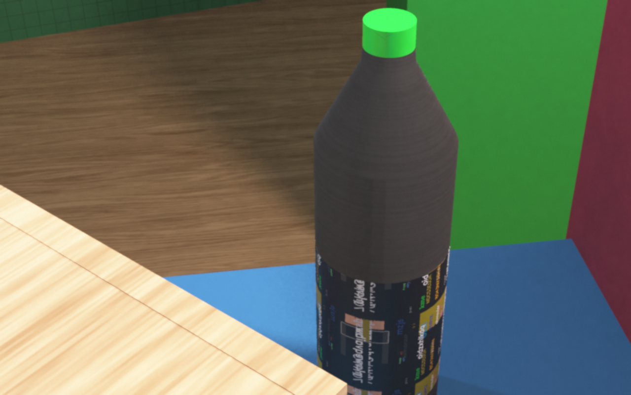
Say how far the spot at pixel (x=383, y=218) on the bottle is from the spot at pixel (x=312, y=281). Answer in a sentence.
I get 278 mm.

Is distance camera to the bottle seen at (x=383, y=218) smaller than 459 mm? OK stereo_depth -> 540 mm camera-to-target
No

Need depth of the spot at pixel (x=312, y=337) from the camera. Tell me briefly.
742 mm from the camera.

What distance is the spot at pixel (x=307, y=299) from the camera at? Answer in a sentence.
That's 777 mm.

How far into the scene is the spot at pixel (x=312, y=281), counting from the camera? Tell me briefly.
796 mm.

